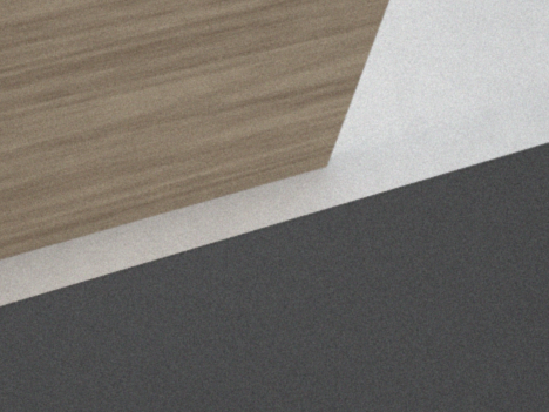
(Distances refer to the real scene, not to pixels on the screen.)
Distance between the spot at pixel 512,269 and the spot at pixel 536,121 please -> 97.1 centimeters
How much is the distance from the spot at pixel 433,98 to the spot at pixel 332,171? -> 26.4 centimeters
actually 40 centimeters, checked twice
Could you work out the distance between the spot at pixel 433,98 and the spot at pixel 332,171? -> 40 centimeters
